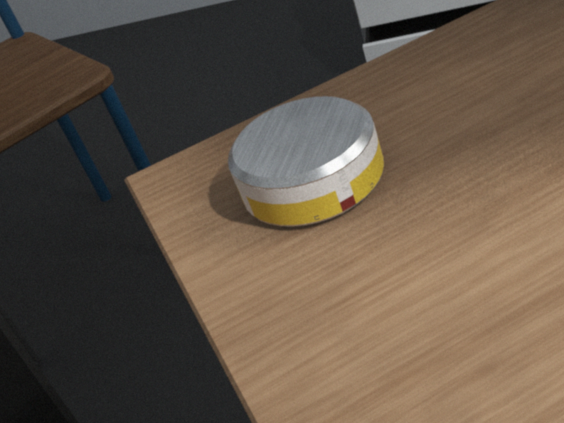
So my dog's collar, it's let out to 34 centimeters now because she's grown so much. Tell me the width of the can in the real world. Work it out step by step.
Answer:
Depth ≈ 45.9 cm
Edges: (236, 185), (377, 138)
Size in pixels = sqrt((377 - 236)^2 + (185 - 138)^2) = 149 px
Focal length ≈ 840 px
True size = depth * size in pixels / focal length = 45.9 * 149 / 840 = 8.1 cm
